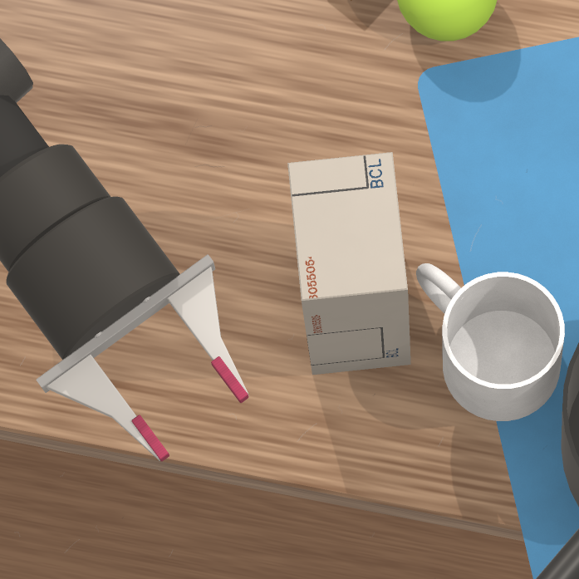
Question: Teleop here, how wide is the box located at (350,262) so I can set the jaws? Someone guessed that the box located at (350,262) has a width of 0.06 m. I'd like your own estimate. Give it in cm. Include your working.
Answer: Depth ≈ 188.9 cm
Edges: (298, 269), (403, 258)
Size in the image = √((403 - 298)² + (269 - 258)²) = 106 px
Focal length ≈ 3110 px
Physical size = depth · size in the image / focal length = 188.9 · 106 / 3110 = 6.4 cm
